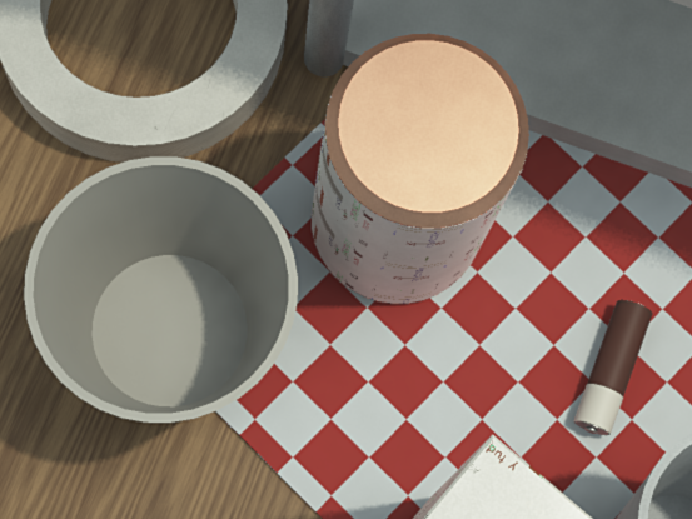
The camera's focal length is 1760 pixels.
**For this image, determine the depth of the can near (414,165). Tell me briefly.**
Estimated at 561 mm.

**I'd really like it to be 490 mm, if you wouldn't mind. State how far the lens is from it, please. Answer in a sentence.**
It's roughly 561 mm from the lens.

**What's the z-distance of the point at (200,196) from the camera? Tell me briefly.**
Approximately 621 mm.

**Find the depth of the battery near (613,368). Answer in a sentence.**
I'd estimate 659 mm.

